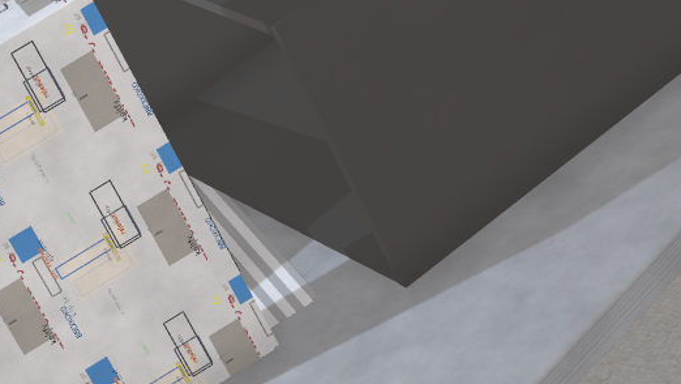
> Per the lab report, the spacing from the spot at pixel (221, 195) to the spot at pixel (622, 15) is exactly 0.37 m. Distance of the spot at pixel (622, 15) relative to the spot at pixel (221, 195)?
0.37 m.
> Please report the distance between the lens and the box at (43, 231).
Approximately 1.72 m.
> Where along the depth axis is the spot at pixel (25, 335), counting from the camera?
Approximately 1.74 m.
